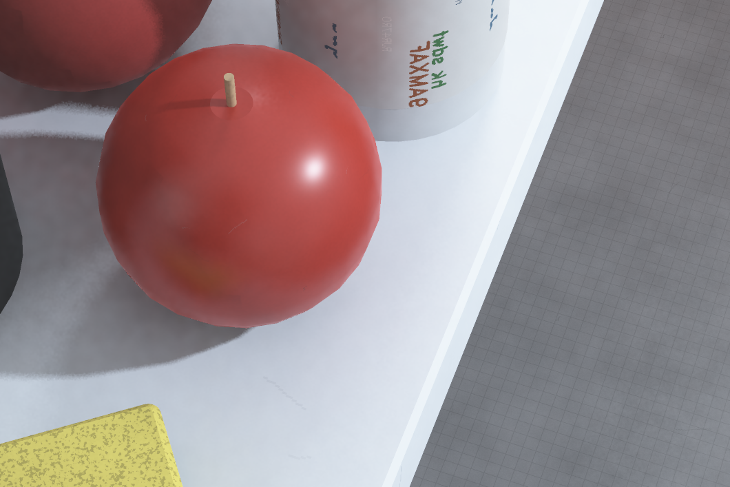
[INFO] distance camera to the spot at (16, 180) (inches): 21.6
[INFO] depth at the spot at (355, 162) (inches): 19
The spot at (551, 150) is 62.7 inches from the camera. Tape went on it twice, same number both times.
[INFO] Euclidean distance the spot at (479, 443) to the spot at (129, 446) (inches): 38.6
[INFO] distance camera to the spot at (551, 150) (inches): 62.7
